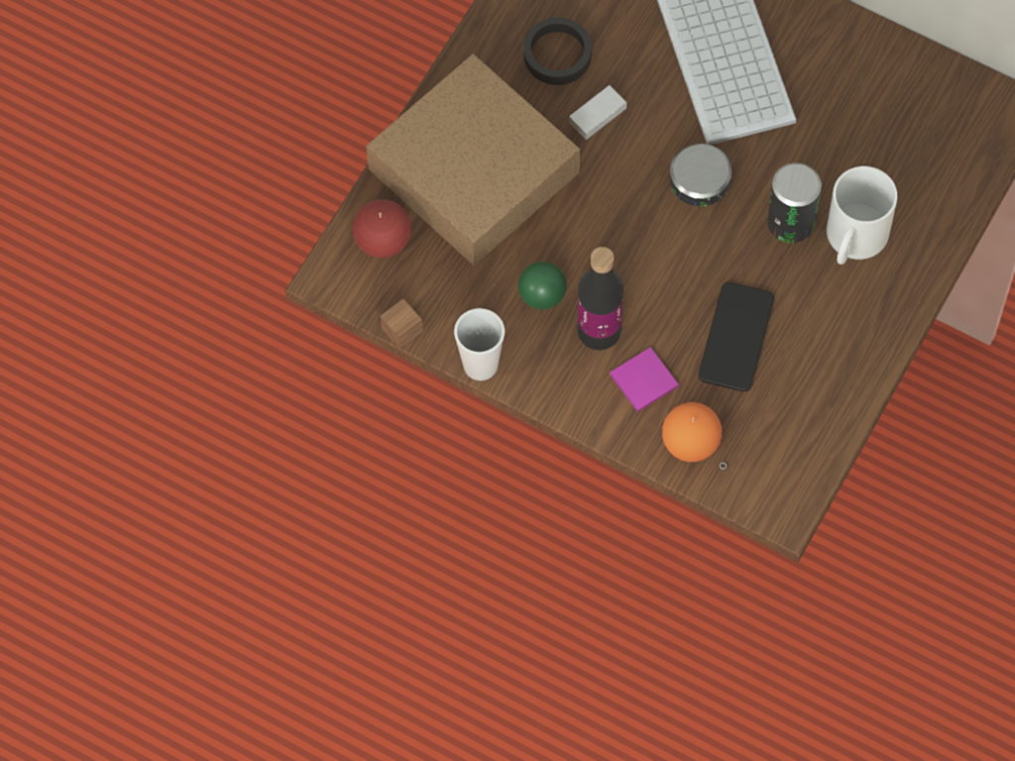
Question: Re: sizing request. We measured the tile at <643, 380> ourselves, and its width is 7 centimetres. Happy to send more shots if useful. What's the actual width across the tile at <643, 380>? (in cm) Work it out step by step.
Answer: Physical size: about 7.0 cm (as stated)
No estimate is needed, so the answer is 7.0 cm.
